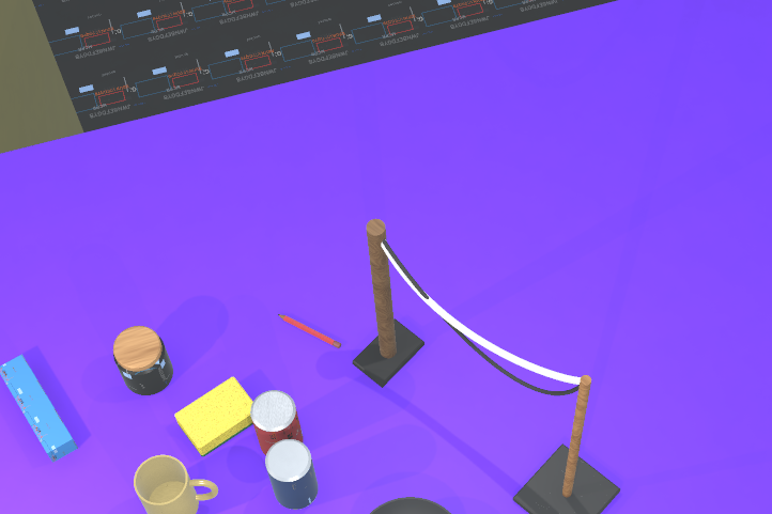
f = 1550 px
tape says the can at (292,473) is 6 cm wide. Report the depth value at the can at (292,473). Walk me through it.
Actual size ≈ 6.0 cm, as given
Endpoints: (271, 480), (314, 467)
Apparent size = √((314 - 271)² + (480 - 467)²) = 45 px
Distance = focal length · actual size / apparent size = 1550 · 6.0 / 45 = 206.7 cm
